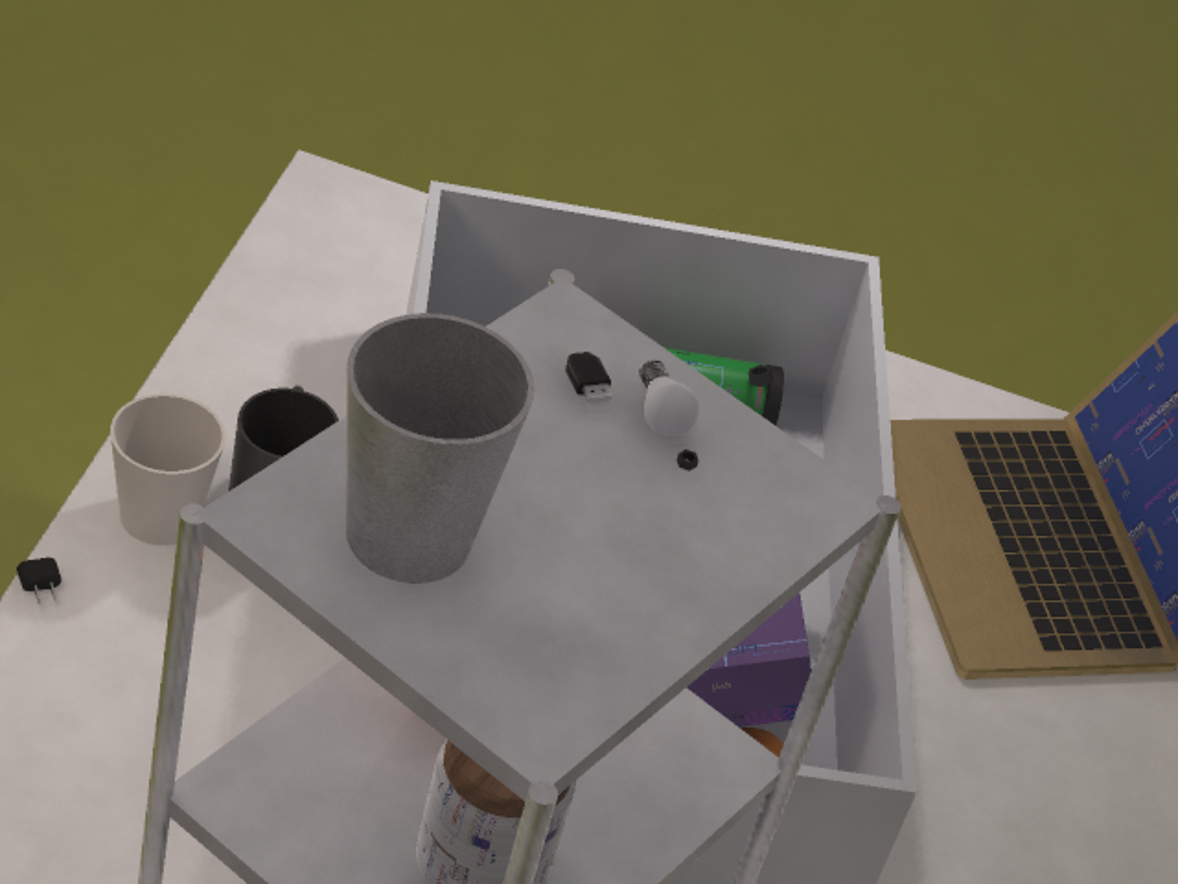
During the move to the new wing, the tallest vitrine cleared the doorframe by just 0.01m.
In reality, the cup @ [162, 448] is 0.08m wide.
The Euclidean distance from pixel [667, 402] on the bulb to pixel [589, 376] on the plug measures 0.05m.
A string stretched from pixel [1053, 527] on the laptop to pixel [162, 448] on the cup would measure 0.79m.
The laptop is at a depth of 2.33m.
